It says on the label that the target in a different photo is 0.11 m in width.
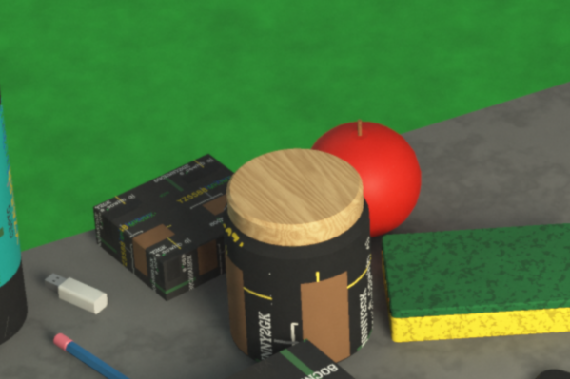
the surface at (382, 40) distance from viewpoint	3.37 m.
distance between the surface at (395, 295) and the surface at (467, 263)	0.05 m.
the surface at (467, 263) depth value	1.6 m.
